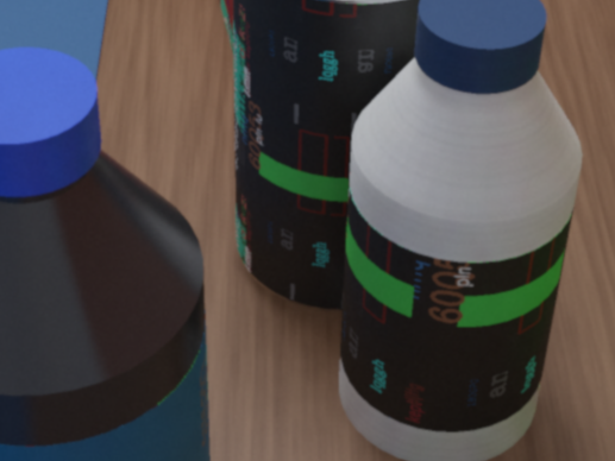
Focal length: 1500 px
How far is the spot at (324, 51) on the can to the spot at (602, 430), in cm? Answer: approx. 13.7 cm
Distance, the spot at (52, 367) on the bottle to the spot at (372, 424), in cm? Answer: approx. 14.9 cm
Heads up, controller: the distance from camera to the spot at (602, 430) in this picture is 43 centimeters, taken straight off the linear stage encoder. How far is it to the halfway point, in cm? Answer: 21.5 cm
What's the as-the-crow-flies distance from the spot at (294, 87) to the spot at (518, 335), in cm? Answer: approx. 8.9 cm
